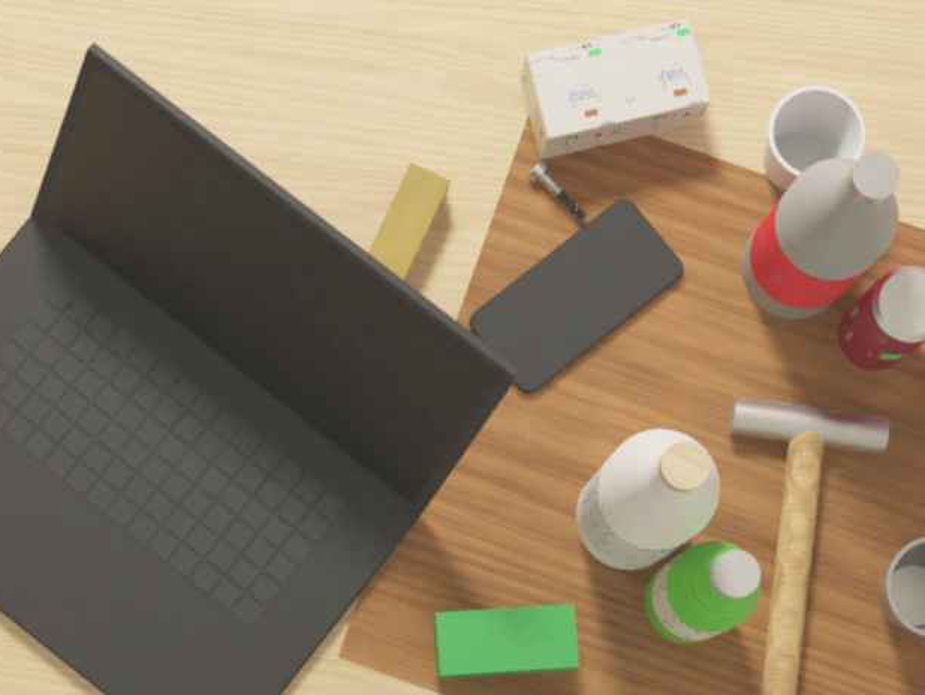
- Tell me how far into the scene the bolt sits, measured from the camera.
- About 209 cm.
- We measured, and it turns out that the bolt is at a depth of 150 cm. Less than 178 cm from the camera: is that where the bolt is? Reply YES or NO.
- YES.
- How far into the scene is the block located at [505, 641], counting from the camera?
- About 143 cm.
